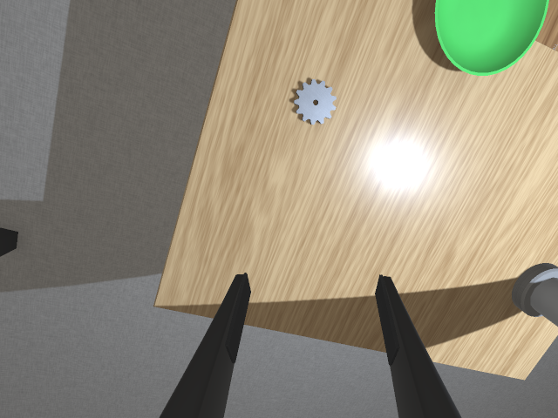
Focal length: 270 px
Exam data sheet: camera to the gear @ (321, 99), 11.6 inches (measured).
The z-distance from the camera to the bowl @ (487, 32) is 10.9 inches.
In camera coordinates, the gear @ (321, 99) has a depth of 11.6 inches.
